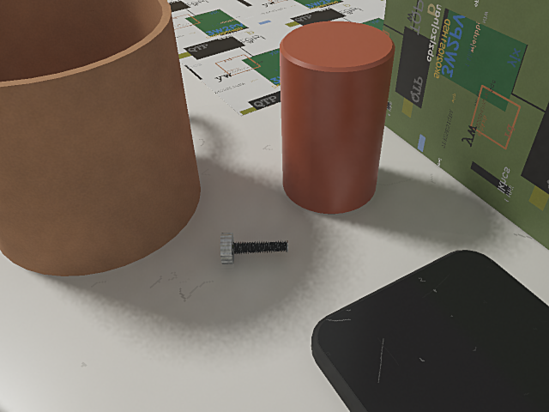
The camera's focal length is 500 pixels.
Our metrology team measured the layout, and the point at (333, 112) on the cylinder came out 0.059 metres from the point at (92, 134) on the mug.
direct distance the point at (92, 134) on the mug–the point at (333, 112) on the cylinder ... 0.059 metres
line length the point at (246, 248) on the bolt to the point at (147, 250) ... 0.029 metres
